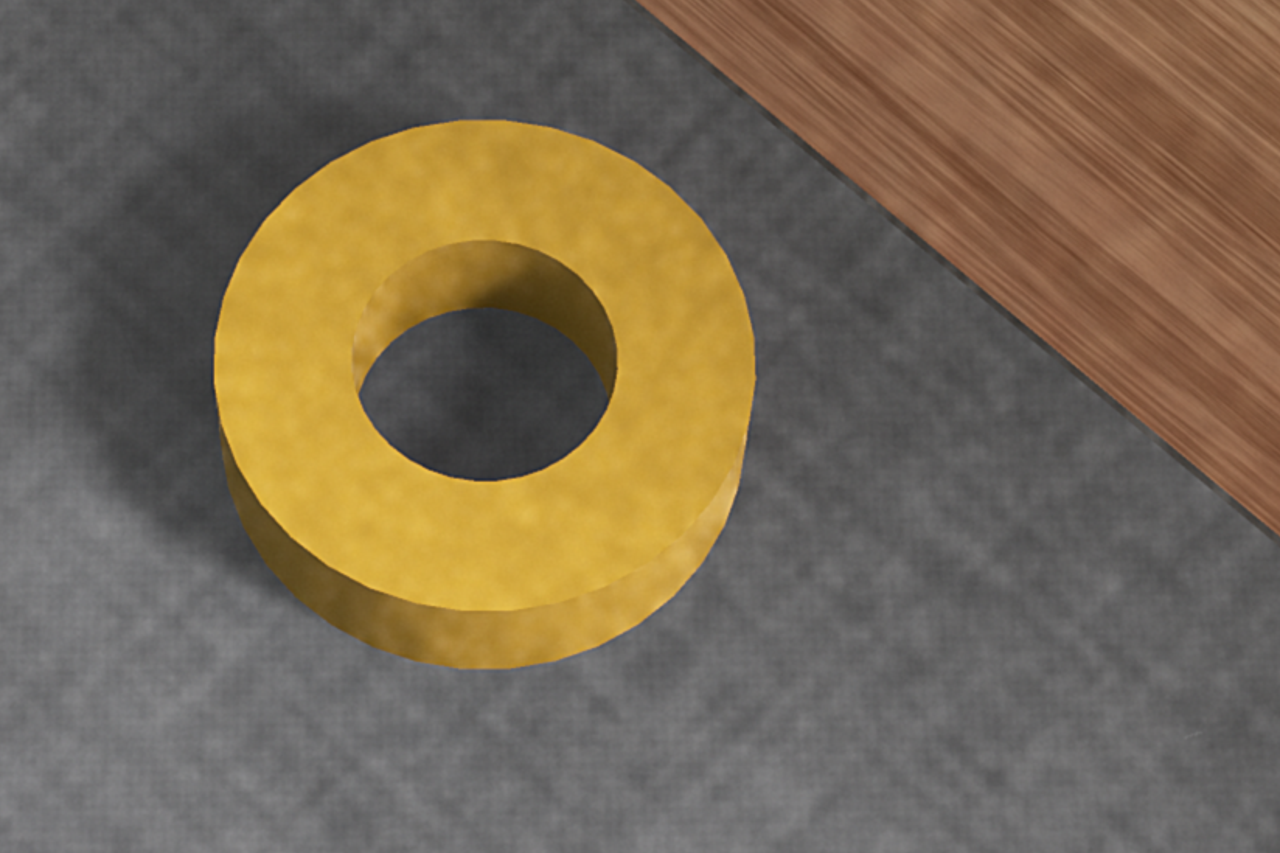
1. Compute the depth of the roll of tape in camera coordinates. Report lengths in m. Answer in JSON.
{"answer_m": 0.536}
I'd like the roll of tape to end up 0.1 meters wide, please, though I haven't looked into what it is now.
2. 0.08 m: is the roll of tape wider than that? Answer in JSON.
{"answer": false}
